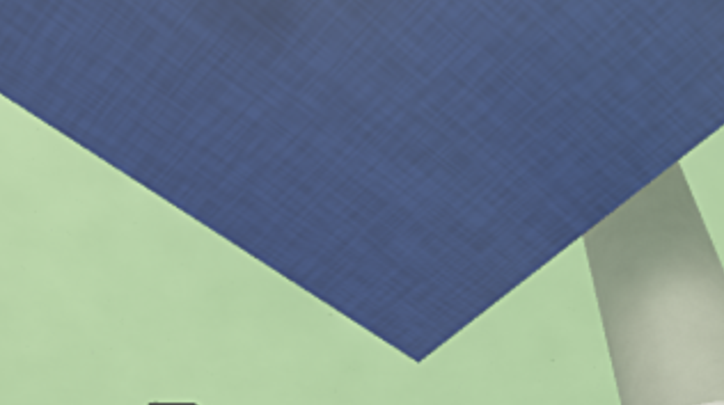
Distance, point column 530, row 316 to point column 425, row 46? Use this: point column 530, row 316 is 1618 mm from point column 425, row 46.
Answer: 1618 mm.
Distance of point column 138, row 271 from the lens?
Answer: 2017 mm.
